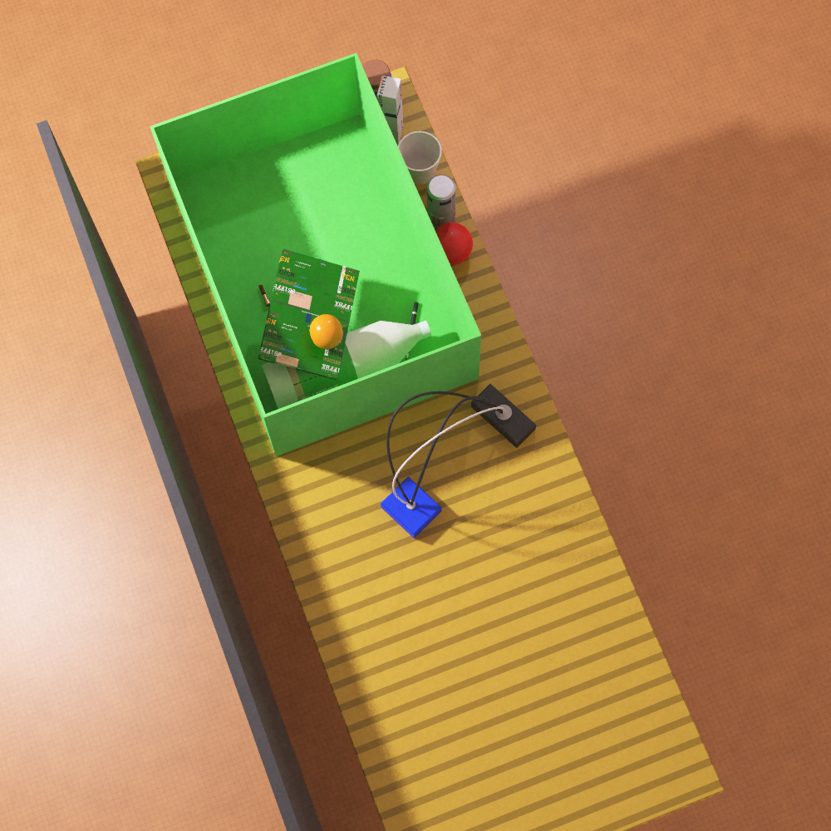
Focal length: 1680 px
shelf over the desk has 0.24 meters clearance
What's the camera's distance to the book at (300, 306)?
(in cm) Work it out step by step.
True size ≈ 14.5 cm
Endpoints: (270, 305), (348, 323)
Size in pixels = sqrt((348 - 270)^2 + (323 - 305)^2) = 80 px
Depth = focal length * true size / size in pixels = 1680 * 14.5 / 80 = 304.5 cm
